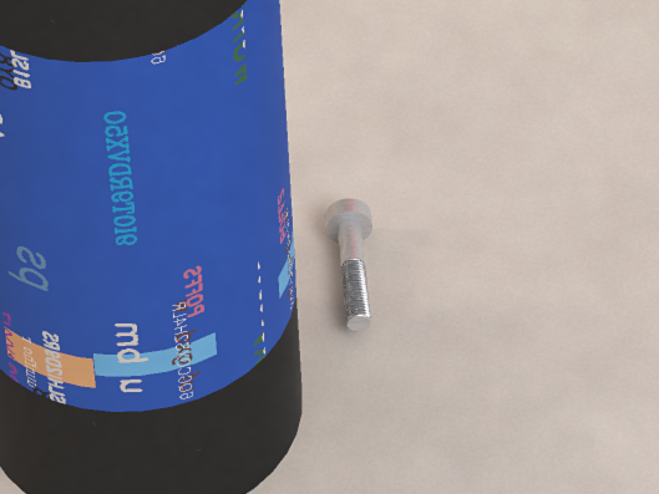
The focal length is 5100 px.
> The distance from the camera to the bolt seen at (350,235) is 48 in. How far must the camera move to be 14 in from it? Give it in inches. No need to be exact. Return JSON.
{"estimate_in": 34}
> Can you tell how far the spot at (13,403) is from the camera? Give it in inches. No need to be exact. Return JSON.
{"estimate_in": 45}
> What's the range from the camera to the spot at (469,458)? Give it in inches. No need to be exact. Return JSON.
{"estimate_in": 46}
